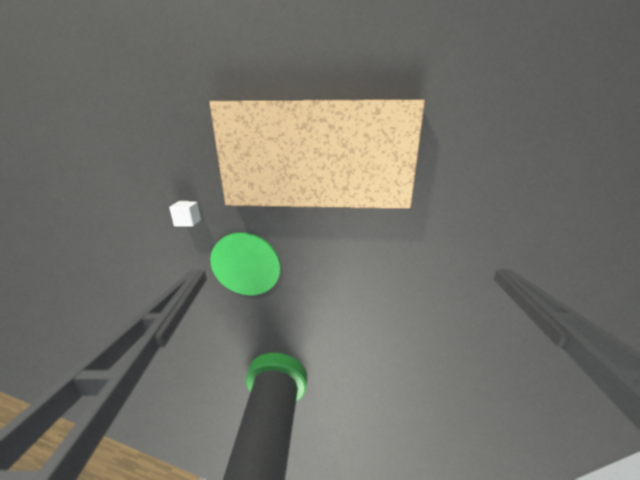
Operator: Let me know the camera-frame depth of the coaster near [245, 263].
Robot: 354 mm.
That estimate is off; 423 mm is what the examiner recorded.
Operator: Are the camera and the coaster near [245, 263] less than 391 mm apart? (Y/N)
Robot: N.
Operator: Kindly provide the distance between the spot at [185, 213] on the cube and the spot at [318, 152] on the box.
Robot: 188 mm.
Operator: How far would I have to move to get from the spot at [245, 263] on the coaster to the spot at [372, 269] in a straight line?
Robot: 184 mm.
